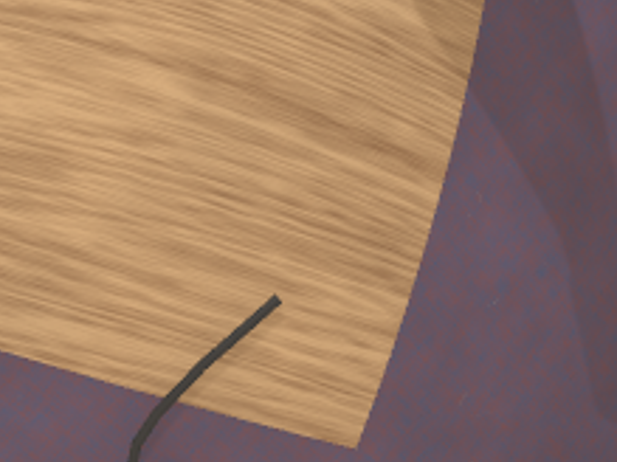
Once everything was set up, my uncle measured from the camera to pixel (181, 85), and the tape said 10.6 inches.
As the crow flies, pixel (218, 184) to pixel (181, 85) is 1.8 inches.
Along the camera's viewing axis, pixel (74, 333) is 10.1 inches out.
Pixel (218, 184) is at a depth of 10.8 inches.
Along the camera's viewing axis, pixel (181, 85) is 10.6 inches out.
